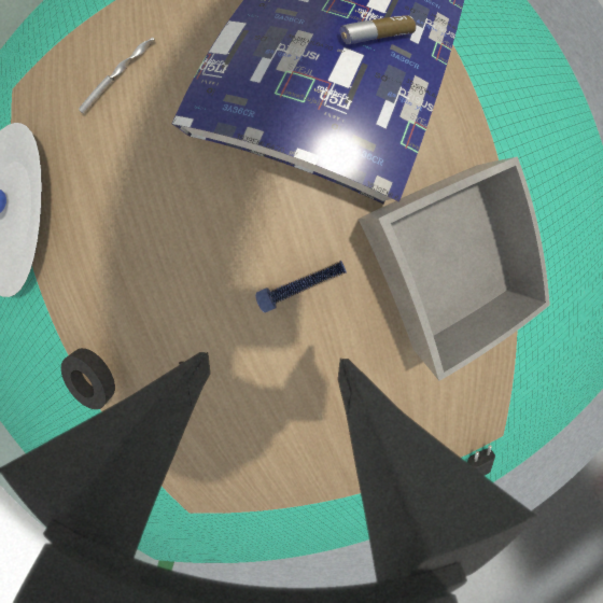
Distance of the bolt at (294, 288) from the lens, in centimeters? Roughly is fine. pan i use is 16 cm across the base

approximately 18 cm

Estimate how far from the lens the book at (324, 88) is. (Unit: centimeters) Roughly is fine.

approximately 12 cm

